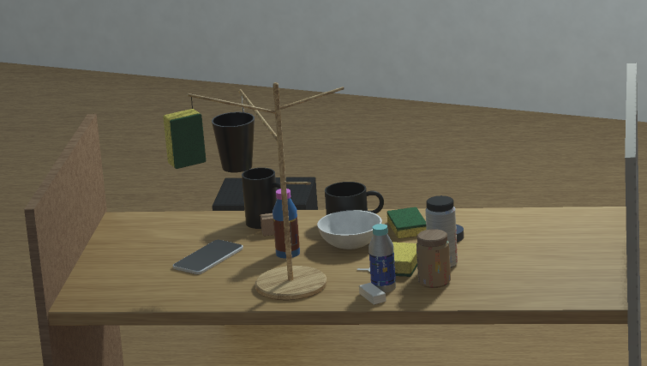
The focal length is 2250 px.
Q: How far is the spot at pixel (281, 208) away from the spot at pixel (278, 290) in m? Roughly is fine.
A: 0.2 metres.
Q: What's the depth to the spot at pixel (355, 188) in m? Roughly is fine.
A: 4.9 metres.
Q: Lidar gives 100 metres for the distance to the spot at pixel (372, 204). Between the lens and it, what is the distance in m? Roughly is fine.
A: I think there's been a mix-up: it looks like 7.4 metres, not 100 metres.
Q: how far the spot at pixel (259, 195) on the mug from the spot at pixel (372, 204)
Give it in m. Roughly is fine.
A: 2.5 metres.
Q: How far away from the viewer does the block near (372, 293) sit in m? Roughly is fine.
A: 4.5 metres.
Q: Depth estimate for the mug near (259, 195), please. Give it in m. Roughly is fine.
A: 4.9 metres.
